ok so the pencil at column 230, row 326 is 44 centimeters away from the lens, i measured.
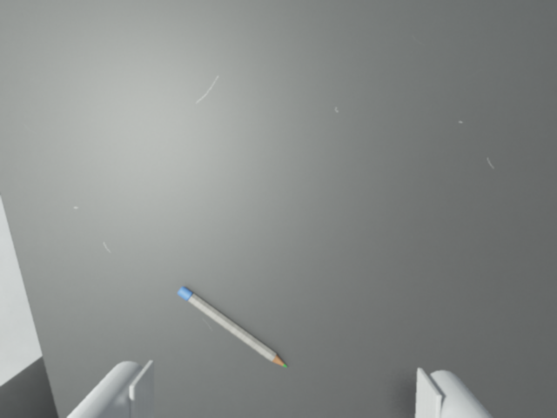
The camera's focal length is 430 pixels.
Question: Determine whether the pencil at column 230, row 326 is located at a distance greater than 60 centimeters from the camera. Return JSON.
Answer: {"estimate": false}

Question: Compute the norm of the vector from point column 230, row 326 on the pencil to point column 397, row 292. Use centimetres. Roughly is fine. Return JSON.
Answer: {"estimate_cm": 18}

